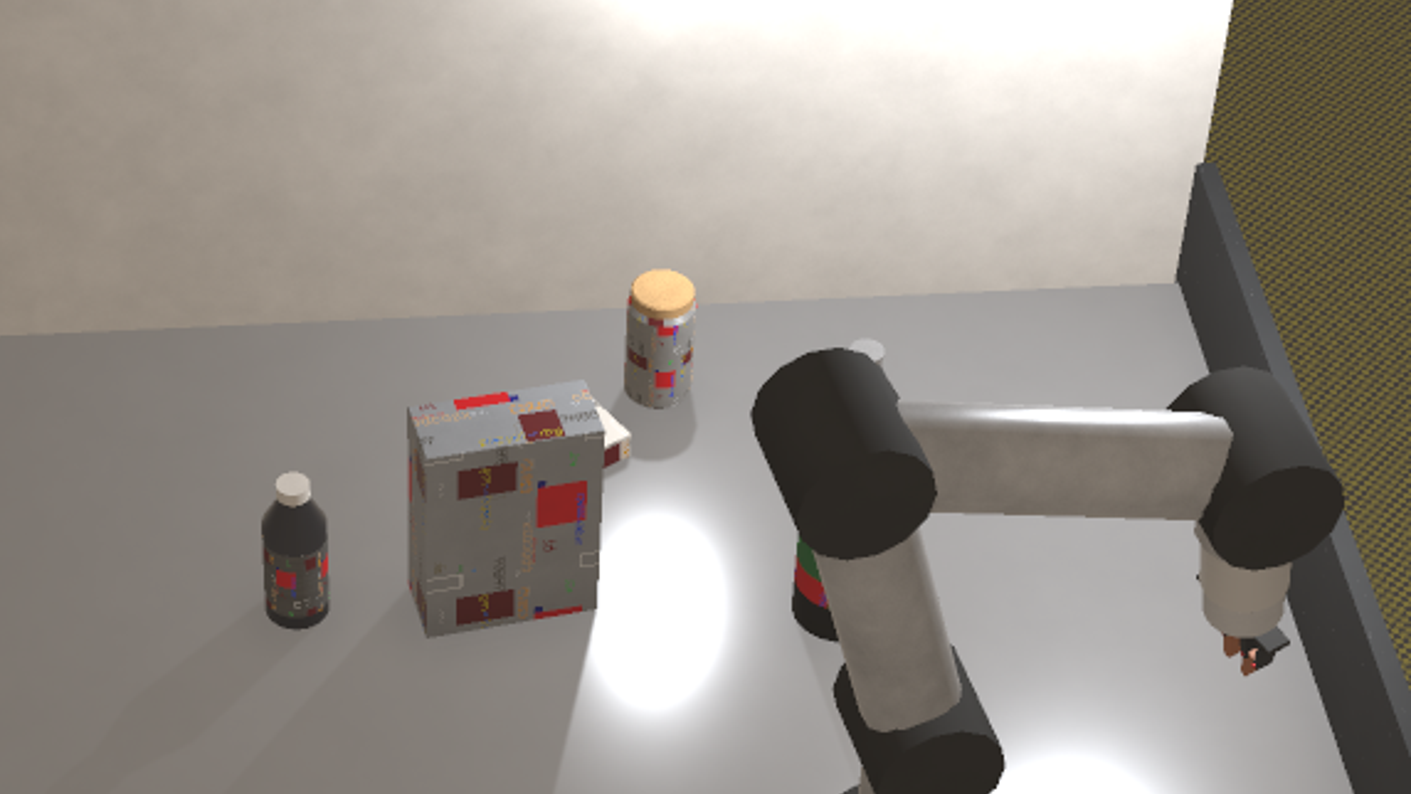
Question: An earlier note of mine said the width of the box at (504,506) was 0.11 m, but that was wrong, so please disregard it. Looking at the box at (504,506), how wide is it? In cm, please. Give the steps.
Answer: Distance from the camera ≈ 321.4 cm
Edge pixels: (408, 512), (600, 506)
Size in pixels = sqrt((600 - 408)^2 + (512 - 506)^2) = 192 px
Focal length ≈ 3640 px
True size = distance from the camera * size in pixels / focal length = 321.4 * 192 / 3640 = 17.0 cm
